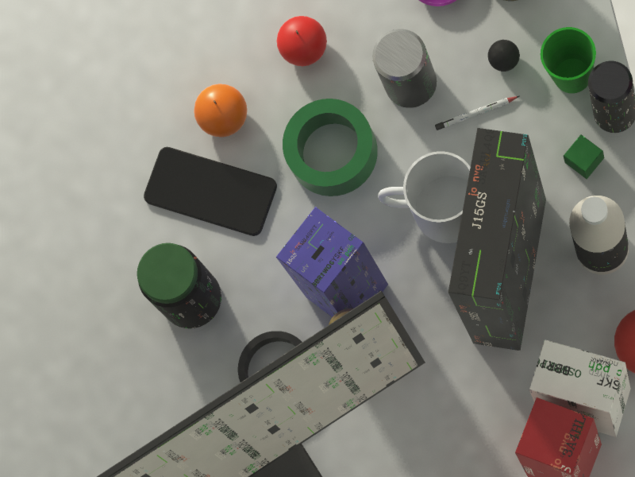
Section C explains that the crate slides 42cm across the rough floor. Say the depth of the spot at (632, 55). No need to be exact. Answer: approx. 405cm
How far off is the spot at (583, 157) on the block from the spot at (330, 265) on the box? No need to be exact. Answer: approx. 38cm
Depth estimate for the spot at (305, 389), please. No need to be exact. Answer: approx. 273cm
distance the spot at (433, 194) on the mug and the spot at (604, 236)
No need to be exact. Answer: approx. 28cm
